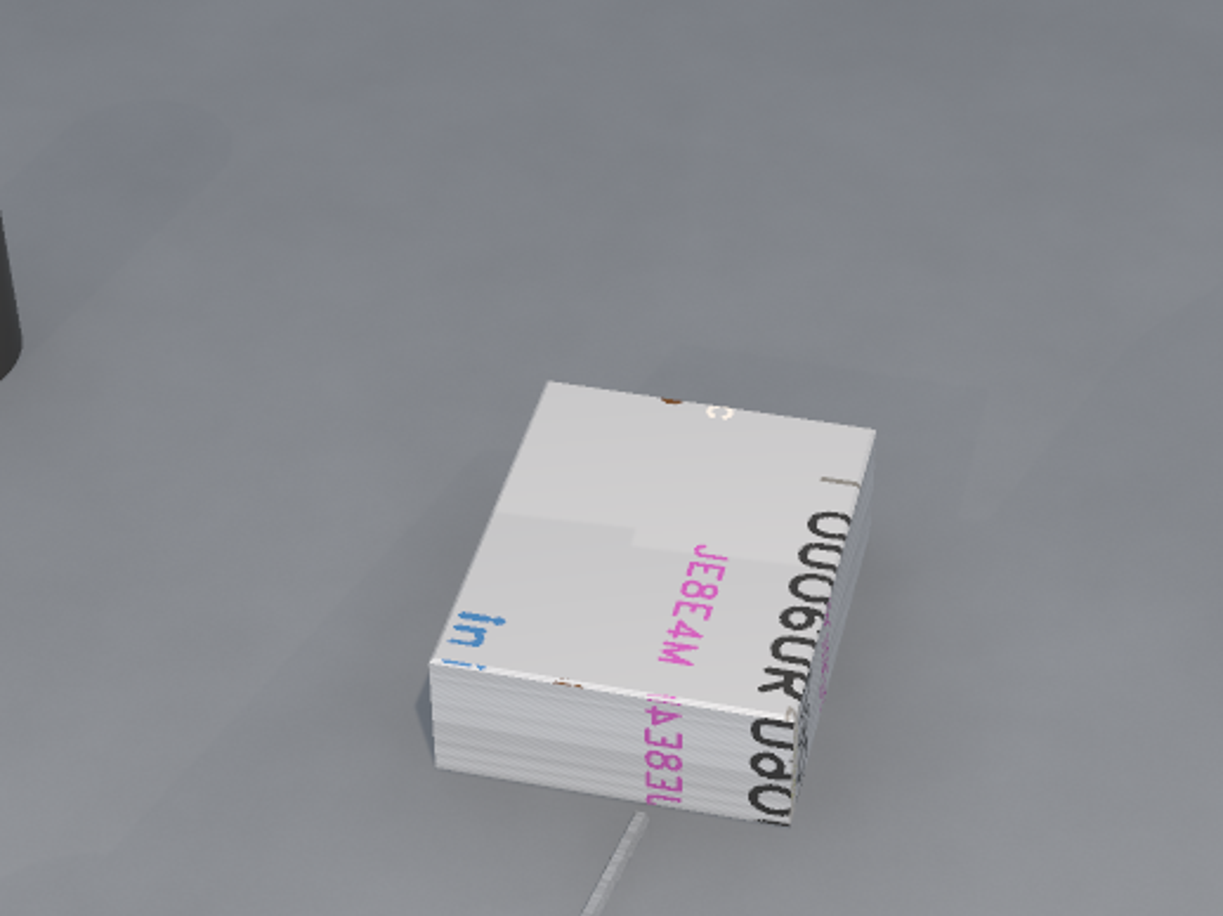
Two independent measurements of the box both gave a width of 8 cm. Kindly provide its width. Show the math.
Physical size ≈ 8.0 cm (given)
No estimate is needed, so the answer is 8.0 cm.
